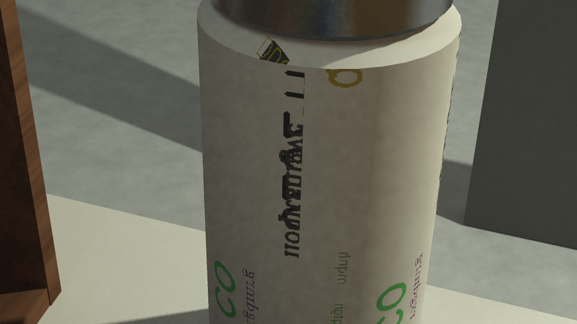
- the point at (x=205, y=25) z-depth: 22.1 centimeters
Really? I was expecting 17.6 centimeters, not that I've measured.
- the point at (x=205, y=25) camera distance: 22.1 centimeters
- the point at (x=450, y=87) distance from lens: 22.9 centimeters
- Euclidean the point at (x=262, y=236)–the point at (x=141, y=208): 150.1 centimeters
